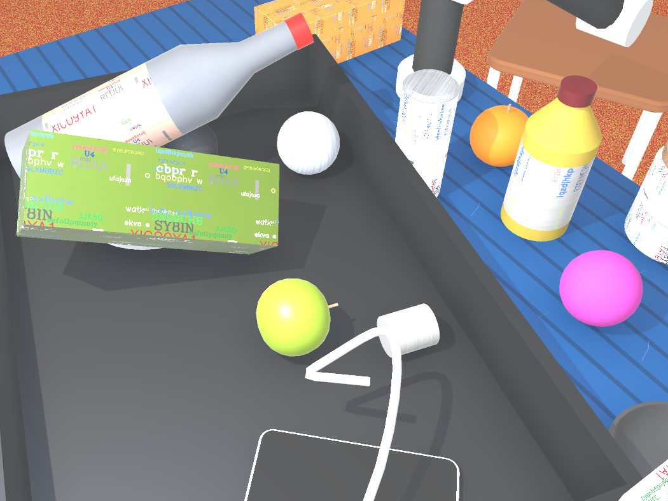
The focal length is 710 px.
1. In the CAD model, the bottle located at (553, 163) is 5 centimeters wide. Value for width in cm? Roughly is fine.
5 centimeters wide.
